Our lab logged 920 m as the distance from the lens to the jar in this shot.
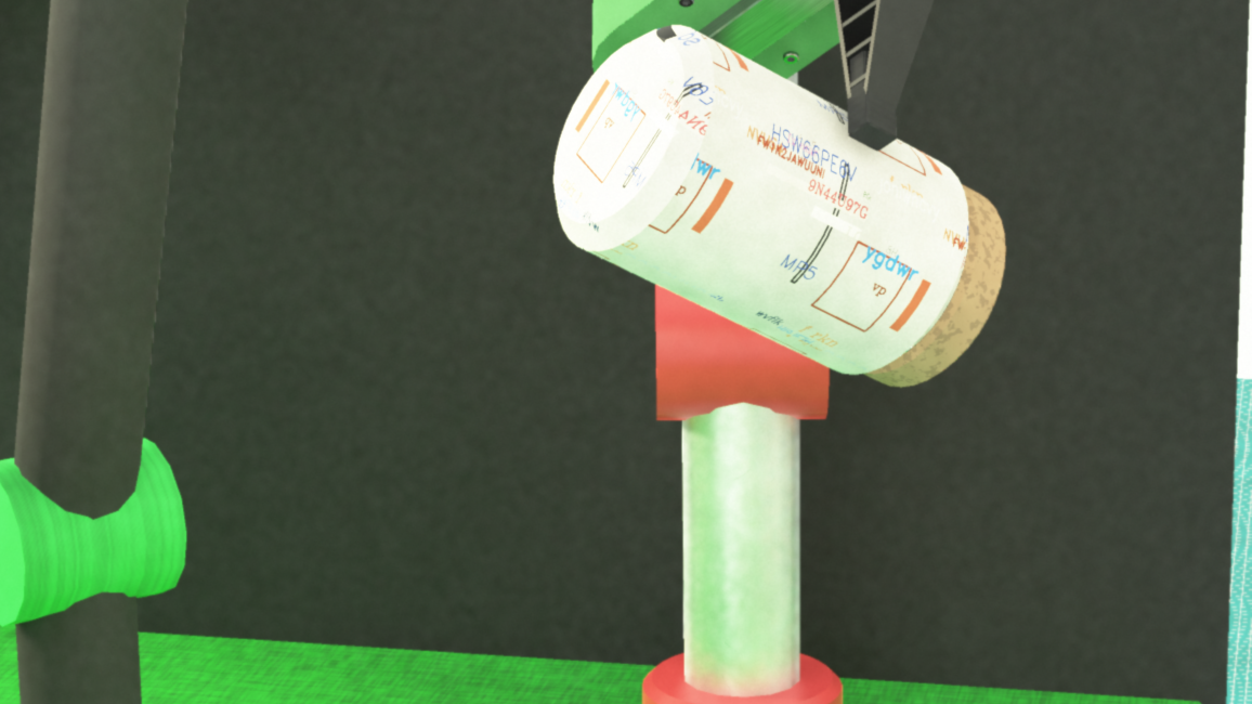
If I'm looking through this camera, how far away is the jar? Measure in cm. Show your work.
920 m can't be right, so I'll go by the picture.
True size: about 6.8 cm
Endpoints: (727, 317), (833, 105)
Size in pixels = sqrt((833 - 727)^2 + (317 - 105)^2) = 237 px
Focal length: about 3210 px
Depth = focal length * true size / size in pixels = 3210 * 6.8 / 237 = 92.1 cm
